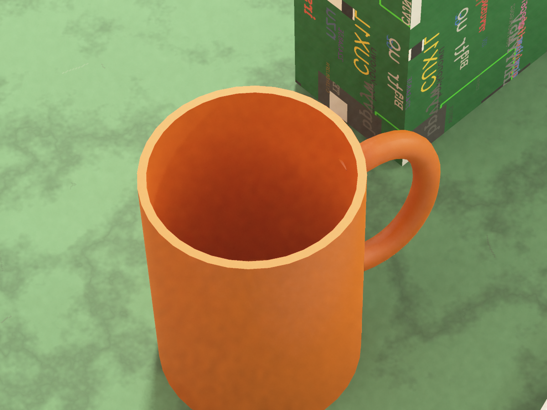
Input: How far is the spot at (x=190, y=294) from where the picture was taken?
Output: 615 millimeters.
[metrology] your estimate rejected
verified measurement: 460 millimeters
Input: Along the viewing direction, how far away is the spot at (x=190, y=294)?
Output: 460 millimeters.
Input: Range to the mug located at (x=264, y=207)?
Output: 514 millimeters.
